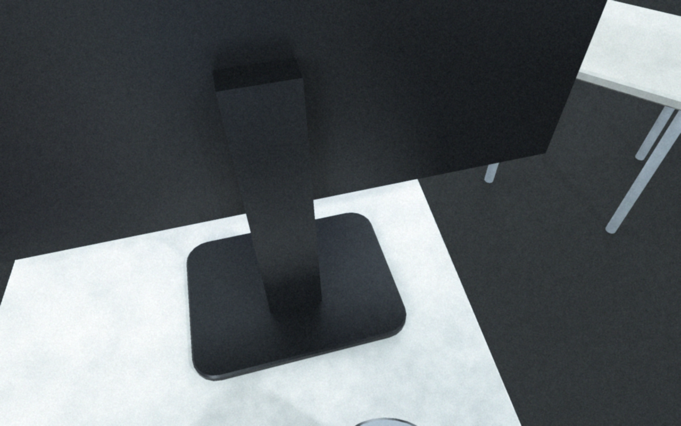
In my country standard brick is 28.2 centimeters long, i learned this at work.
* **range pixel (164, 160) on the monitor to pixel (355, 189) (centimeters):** 16.4
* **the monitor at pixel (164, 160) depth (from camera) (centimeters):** 35.3
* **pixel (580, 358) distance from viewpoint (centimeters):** 114.5
